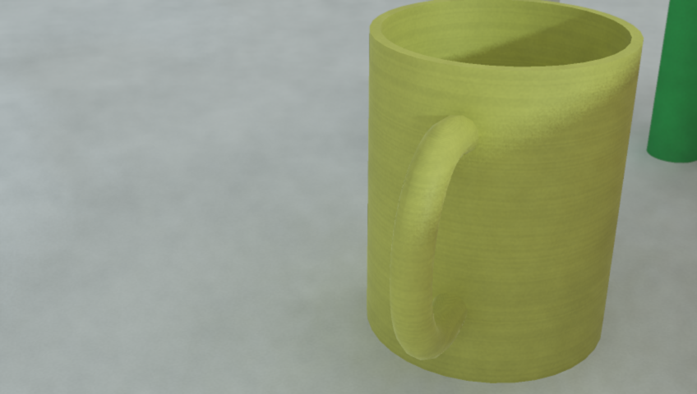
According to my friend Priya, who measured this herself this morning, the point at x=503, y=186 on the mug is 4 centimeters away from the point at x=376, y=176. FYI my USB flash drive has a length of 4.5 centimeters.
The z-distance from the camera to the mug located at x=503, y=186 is 23 centimeters.
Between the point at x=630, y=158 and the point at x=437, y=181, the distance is 22 centimeters.
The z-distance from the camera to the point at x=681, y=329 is 27 centimeters.
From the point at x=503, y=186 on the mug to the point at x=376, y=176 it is 4 centimeters.
